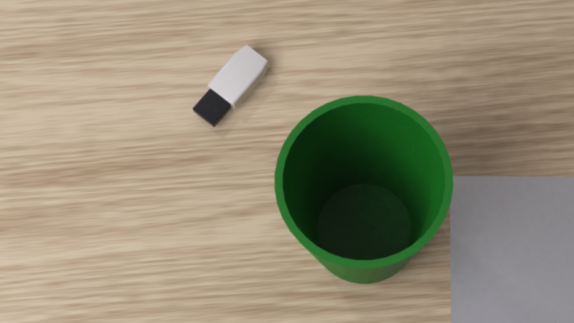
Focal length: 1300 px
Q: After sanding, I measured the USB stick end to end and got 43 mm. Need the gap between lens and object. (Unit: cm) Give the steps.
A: True size = 4.3 cm, as given
Edge pixels: (202, 118), (258, 54)
Apparent size = √((258 - 202)² + (118 - 54)²) = 85 px
Distance = focal length × true size / apparent size = 1300 × 4.3 / 85 = 65.8 cm
